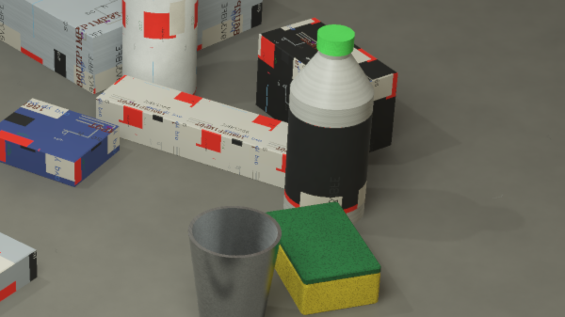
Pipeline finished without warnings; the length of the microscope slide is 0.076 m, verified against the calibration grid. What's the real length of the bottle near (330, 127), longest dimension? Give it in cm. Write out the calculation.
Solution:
Distance: about 150.9 cm
Edge pixels: (323, 203), (337, 24)
Span in the image = sqrt((337 - 323)^2 + (203 - 24)^2) = 180 px
Focal length: about 1840 px
True span = distance * span in the image / focal length = 150.9 * 180 / 1840 = 14.8 cm
